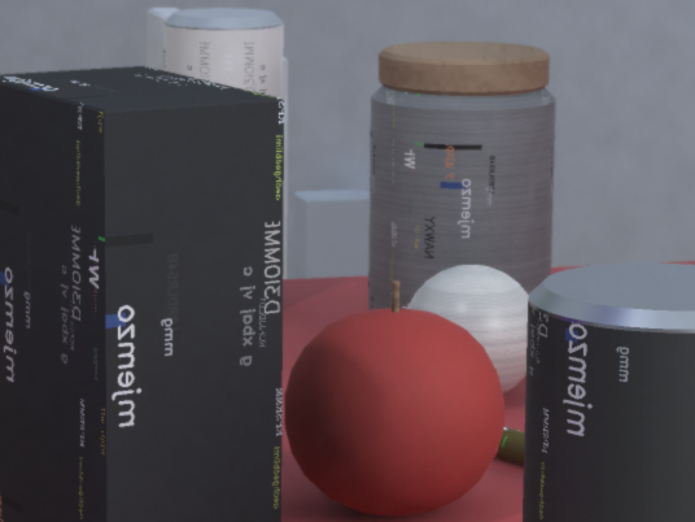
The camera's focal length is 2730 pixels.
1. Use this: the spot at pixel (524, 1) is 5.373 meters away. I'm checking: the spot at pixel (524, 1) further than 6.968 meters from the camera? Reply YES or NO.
NO
